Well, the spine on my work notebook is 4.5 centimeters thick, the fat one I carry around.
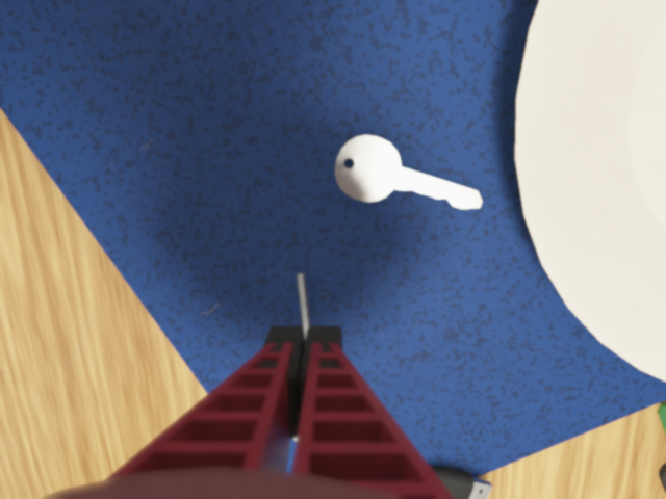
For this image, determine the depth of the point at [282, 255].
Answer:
17.7 centimeters.
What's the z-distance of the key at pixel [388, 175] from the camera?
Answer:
16.4 centimeters.
